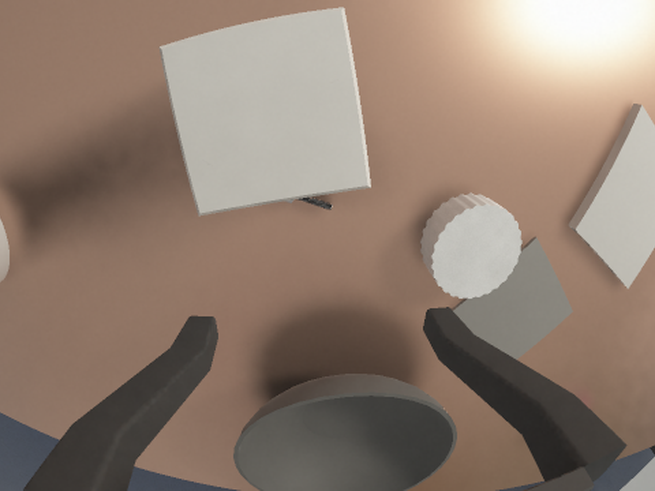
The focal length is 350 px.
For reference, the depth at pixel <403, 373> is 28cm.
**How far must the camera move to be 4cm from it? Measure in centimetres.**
24

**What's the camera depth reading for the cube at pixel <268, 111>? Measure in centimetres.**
12.4

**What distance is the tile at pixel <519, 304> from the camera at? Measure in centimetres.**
25.7

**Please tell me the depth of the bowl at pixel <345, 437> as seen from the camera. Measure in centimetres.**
30.7

